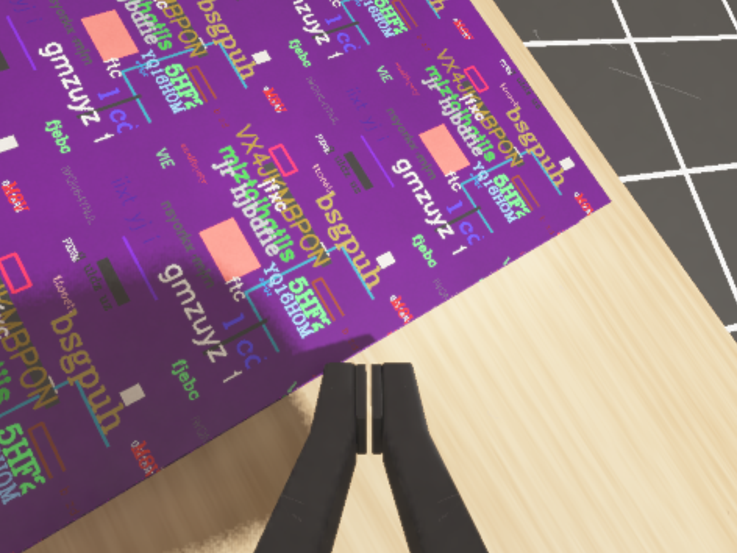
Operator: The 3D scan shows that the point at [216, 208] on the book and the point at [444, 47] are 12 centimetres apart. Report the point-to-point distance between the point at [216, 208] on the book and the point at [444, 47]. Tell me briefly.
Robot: It comes to 12 centimetres.
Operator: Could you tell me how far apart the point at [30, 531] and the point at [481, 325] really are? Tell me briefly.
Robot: I get 16.2 centimetres.
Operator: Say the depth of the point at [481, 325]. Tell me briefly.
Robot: Depth: 21.4 centimetres.
